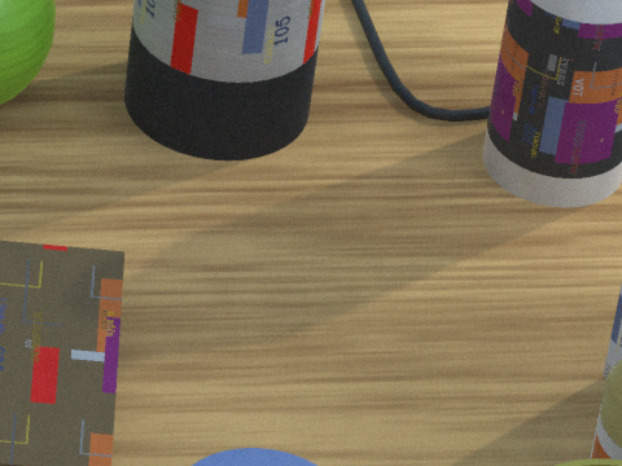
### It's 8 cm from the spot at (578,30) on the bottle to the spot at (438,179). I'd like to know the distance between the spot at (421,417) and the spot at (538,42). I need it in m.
The direct distance between the spot at (421,417) and the spot at (538,42) works out to 0.13 metres.

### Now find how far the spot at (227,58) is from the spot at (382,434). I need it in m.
From the spot at (382,434) to the spot at (227,58) it is 0.14 metres.

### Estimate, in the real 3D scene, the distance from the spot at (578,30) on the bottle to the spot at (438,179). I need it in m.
From the spot at (578,30) on the bottle to the spot at (438,179) it is 0.08 metres.

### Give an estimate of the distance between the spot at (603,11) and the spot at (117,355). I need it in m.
As the crow flies, the spot at (603,11) to the spot at (117,355) is 0.19 metres.

